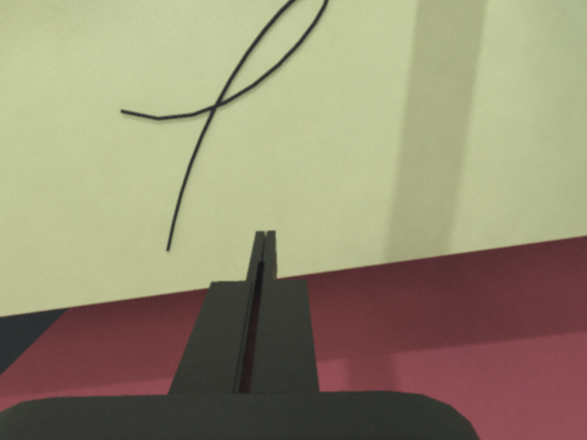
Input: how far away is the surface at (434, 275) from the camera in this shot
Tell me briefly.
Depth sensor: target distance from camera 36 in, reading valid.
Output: Using the given value, 36 in.
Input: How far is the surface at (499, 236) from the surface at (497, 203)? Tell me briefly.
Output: It comes to 1.5 in.
